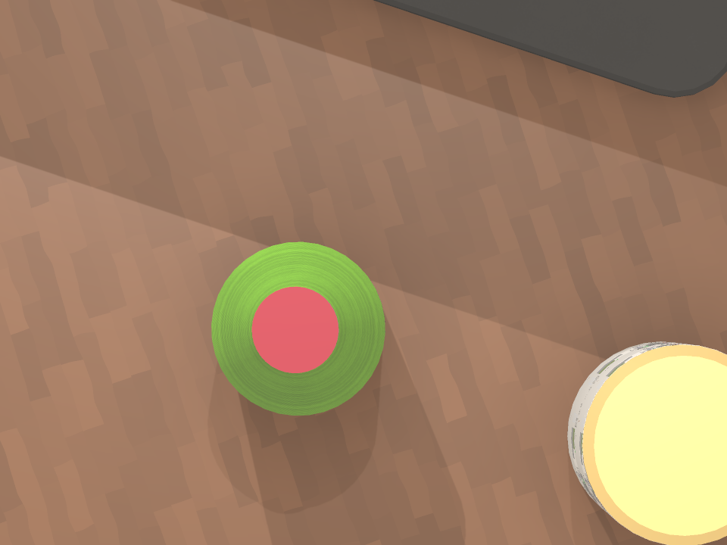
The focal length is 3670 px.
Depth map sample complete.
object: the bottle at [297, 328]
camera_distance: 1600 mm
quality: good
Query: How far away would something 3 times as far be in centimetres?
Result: 480 cm.
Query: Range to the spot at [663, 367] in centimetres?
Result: 169 cm.
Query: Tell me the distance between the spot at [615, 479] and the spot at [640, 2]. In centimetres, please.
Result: 26 cm.
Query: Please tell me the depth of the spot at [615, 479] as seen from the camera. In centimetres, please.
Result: 169 cm.
